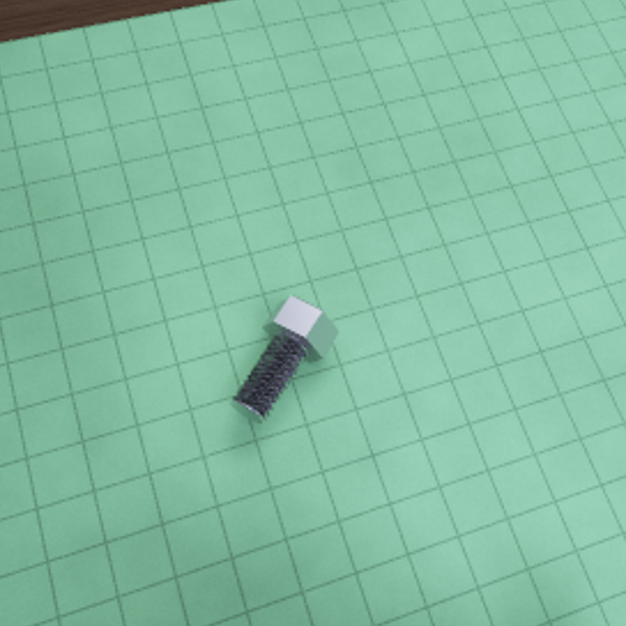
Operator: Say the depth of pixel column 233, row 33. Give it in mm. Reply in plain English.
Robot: The camera is 296 mm from pixel column 233, row 33.
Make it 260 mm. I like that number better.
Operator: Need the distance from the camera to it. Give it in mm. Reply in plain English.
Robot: About 296 mm.
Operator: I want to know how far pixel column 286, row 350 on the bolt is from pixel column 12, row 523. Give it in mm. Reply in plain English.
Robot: It comes to 92 mm.
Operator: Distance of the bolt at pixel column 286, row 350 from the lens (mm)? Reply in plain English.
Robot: 214 mm, roughly.
